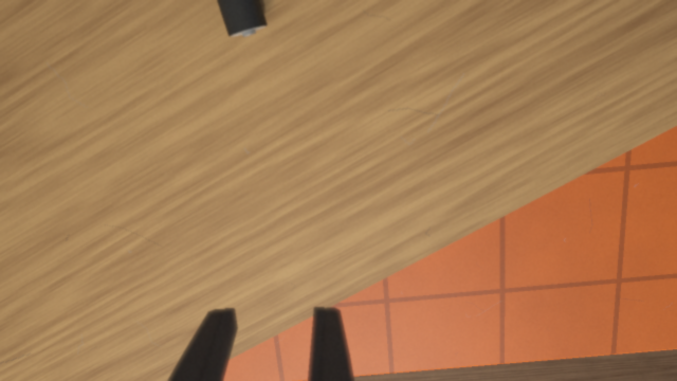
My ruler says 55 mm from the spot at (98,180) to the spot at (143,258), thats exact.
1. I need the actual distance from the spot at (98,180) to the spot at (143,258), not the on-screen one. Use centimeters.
5.5 centimeters
